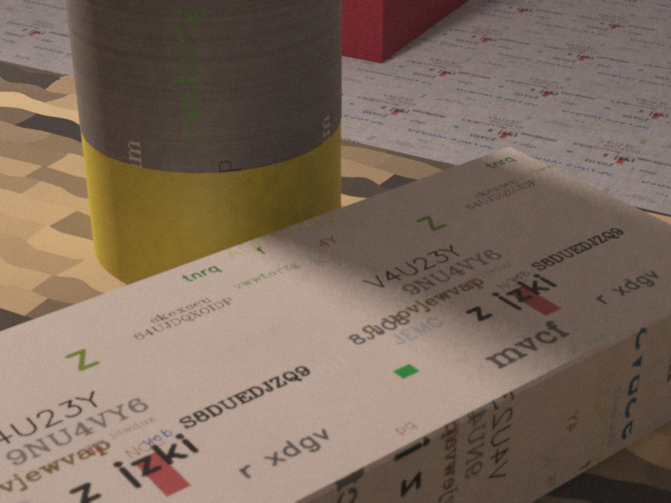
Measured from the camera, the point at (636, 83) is 2.201 m away.
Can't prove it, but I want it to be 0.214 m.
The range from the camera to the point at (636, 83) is 2.201 m.
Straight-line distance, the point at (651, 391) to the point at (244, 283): 0.099 m.
